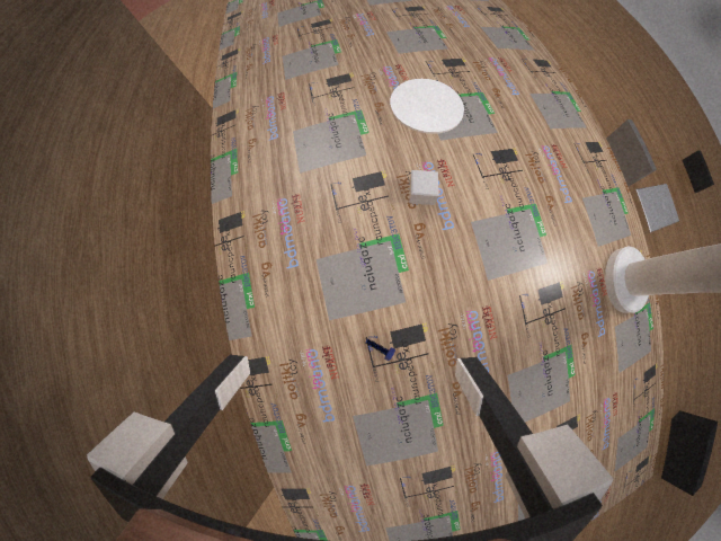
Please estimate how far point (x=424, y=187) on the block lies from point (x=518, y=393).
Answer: About 25.7 cm
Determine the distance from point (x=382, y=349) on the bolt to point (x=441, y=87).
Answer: About 35.1 cm
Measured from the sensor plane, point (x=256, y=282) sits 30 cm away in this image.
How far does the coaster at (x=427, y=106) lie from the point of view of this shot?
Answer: About 30.7 cm
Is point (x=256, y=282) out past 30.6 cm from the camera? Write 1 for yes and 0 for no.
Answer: 0
